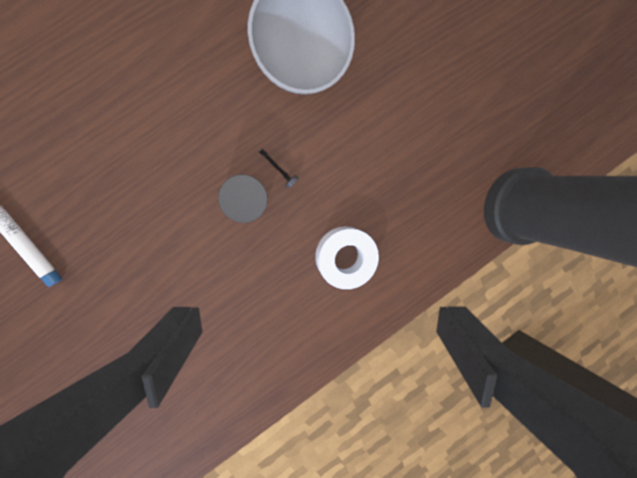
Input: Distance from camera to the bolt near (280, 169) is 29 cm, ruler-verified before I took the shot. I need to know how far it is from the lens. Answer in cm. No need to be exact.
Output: 29
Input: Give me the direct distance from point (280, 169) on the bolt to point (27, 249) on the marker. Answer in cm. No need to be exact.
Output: 23
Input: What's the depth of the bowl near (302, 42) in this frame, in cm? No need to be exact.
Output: 28
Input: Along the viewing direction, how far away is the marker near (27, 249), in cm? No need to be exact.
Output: 26
